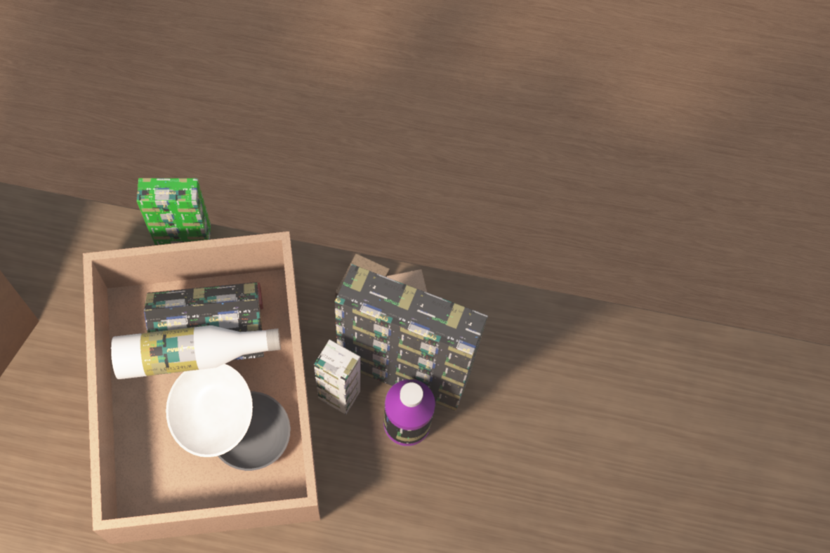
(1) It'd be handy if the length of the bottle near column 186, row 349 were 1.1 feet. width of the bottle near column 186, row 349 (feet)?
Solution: 0.2
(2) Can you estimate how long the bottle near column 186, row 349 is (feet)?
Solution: 0.8
